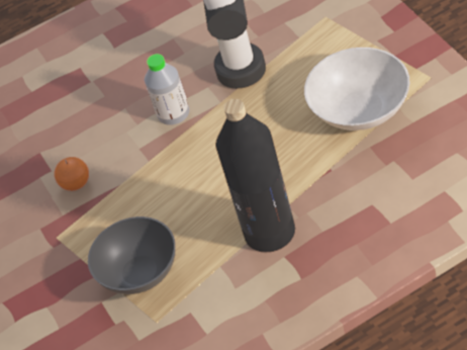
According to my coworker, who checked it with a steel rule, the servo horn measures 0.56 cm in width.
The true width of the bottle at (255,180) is 8 cm.
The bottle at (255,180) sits 192 cm from the camera.
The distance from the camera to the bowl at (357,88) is 226 cm.
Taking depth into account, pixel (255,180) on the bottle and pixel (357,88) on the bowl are 41 cm apart.
